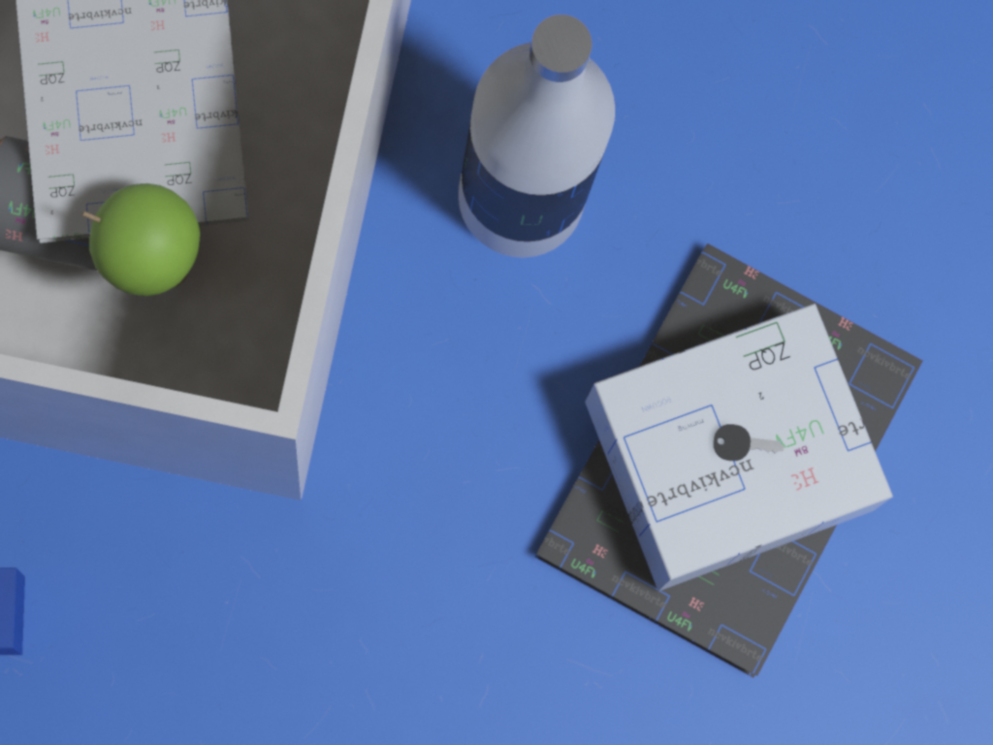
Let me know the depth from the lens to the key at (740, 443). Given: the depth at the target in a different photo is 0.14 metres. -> 1.54 metres
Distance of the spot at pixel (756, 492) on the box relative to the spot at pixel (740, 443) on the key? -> 0.03 metres
